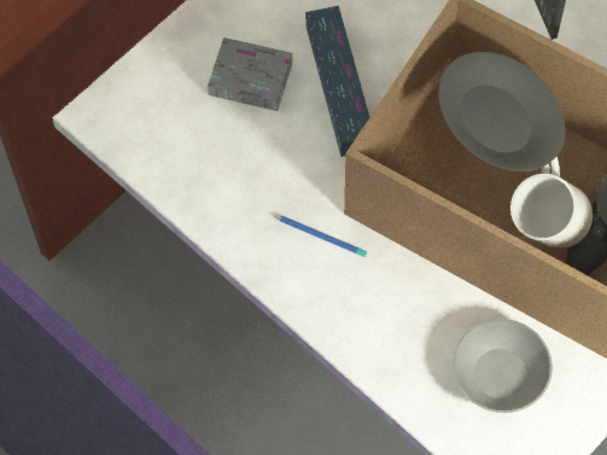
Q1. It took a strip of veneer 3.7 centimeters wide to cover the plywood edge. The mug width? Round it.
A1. 9 centimeters, roughly.

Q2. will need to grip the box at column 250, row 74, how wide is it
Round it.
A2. I'd estimate 10 centimeters.

